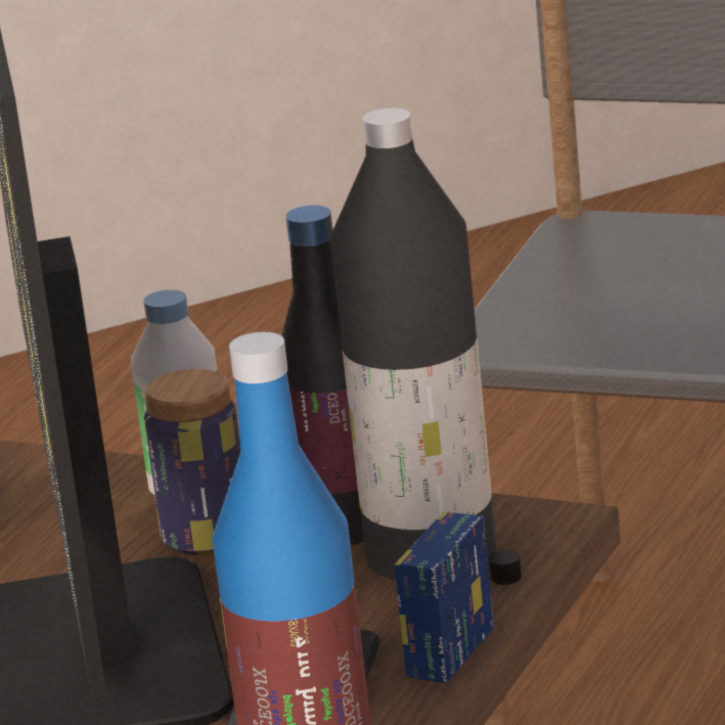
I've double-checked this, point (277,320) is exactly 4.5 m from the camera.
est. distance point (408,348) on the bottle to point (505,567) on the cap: 0.16 m
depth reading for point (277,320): 4.5 m
